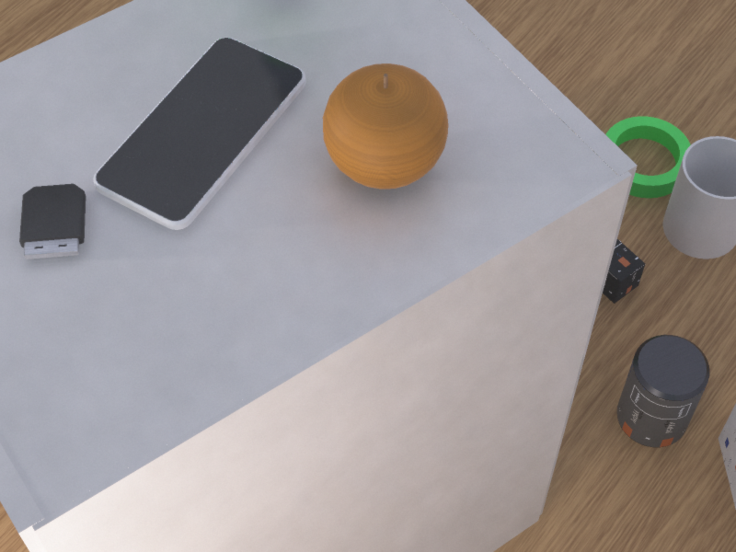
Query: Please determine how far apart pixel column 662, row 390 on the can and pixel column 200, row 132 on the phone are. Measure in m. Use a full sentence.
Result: As the crow flies, pixel column 662, row 390 on the can to pixel column 200, row 132 on the phone is 0.599 m.
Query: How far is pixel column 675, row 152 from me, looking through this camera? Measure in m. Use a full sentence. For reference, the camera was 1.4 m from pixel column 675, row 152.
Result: The camera is separated from pixel column 675, row 152 by 1.4 m.
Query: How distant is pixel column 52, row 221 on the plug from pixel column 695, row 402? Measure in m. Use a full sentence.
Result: Between pixel column 52, row 221 on the plug and pixel column 695, row 402, the distance is 0.66 m.
